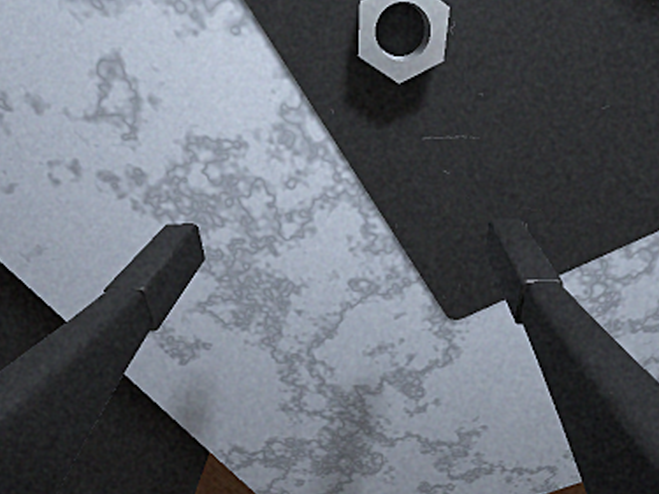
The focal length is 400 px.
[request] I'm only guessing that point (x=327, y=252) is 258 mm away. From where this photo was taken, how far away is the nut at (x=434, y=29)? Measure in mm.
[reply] Around 158 mm.
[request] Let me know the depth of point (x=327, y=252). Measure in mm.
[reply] Around 252 mm.
